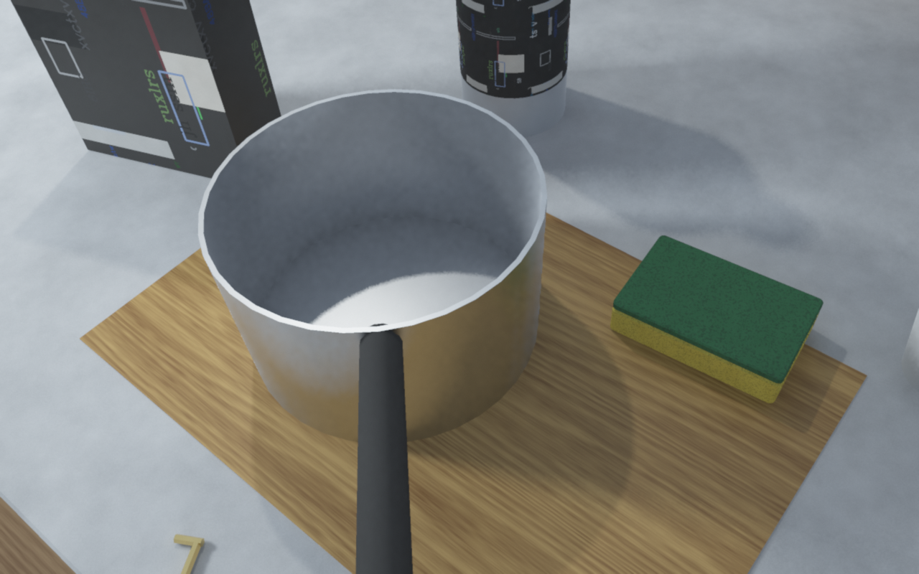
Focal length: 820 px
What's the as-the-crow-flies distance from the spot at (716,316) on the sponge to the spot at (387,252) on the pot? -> around 23.2 cm
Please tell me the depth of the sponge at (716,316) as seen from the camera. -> around 50.8 cm
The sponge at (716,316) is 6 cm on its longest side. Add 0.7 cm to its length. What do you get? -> 6.7 cm
